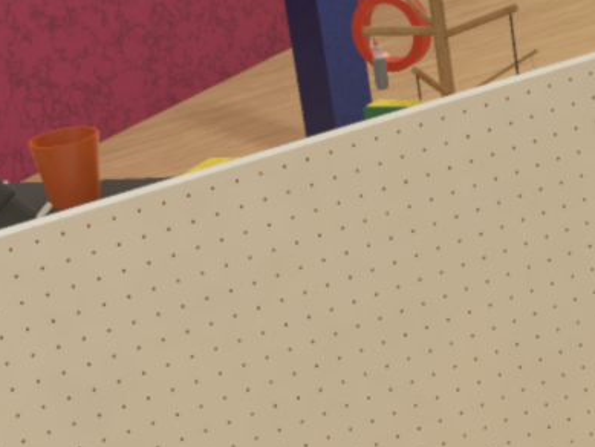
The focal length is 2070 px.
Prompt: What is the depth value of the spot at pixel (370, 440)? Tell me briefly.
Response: Around 6.8 feet.

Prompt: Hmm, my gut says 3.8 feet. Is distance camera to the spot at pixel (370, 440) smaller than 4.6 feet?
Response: no

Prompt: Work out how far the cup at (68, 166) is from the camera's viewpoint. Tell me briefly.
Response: 8 feet, roughly.

